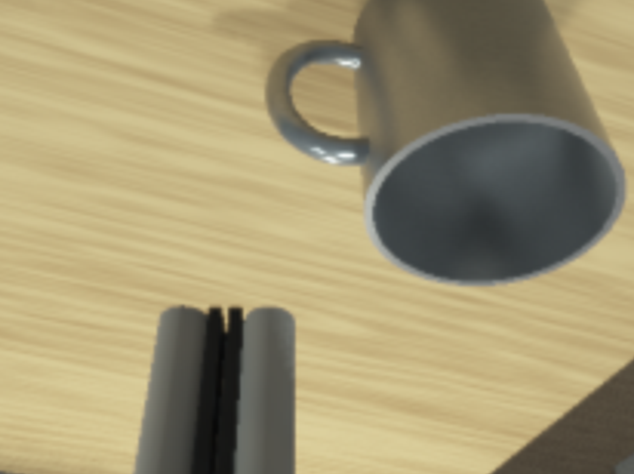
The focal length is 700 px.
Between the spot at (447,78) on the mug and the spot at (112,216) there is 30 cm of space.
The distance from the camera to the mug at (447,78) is 28.7 cm.
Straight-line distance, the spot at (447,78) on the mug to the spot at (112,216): 30 cm.
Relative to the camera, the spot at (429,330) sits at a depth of 61.5 cm.
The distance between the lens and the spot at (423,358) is 64.9 cm.
